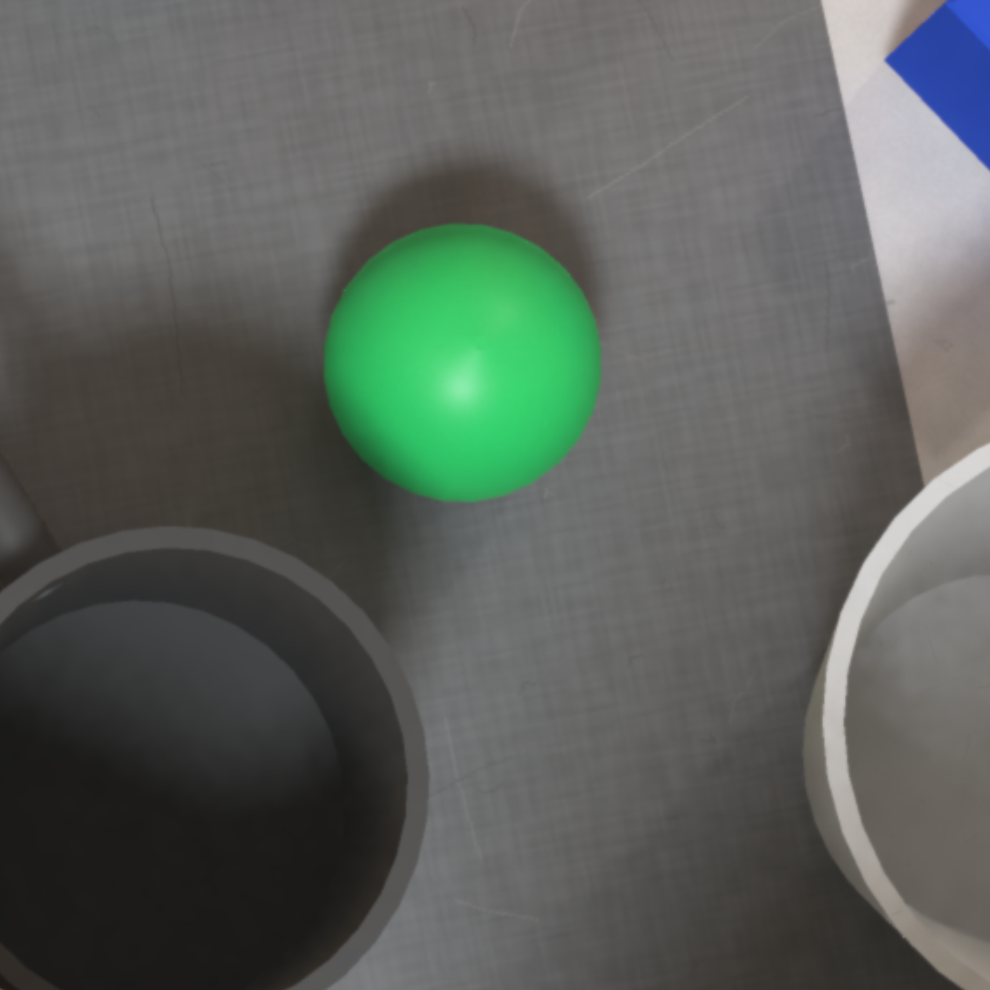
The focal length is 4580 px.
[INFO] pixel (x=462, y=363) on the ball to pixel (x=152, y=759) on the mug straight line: 0.082 metres
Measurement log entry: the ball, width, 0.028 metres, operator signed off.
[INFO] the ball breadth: 0.028 metres
